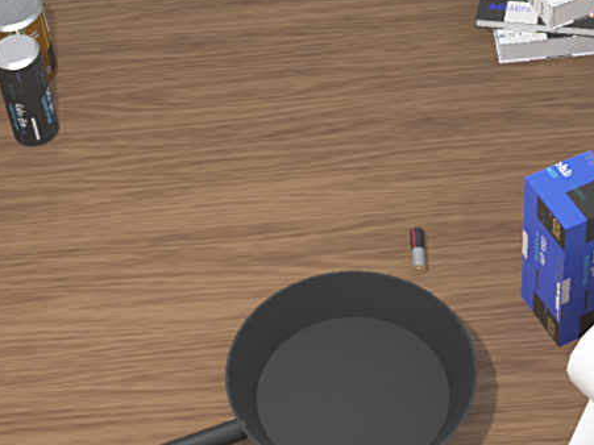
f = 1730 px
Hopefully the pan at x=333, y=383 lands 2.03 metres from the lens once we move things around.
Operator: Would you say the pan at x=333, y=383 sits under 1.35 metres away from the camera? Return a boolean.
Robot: False
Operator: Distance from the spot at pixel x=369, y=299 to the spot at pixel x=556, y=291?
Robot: 0.19 metres
